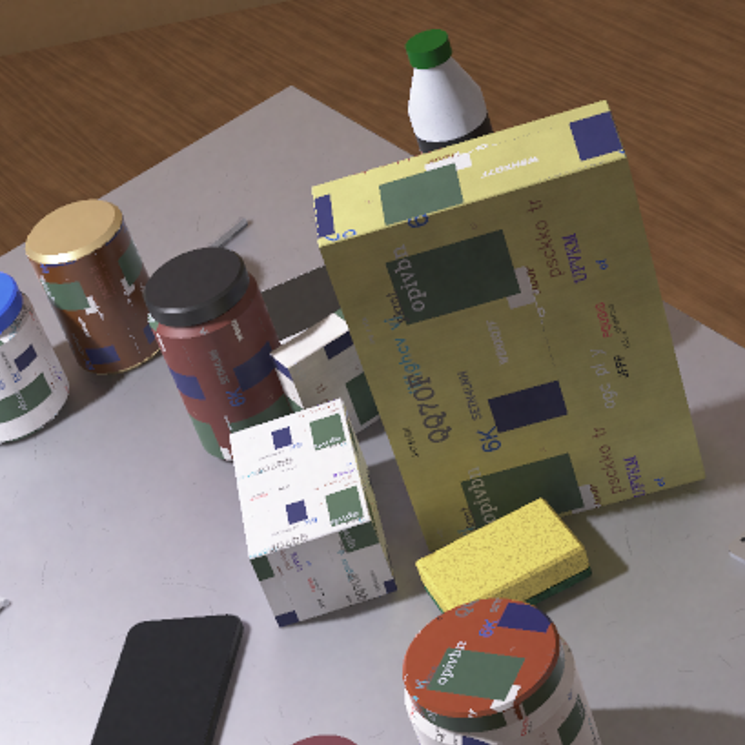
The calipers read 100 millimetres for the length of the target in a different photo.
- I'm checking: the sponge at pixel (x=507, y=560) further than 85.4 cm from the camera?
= yes
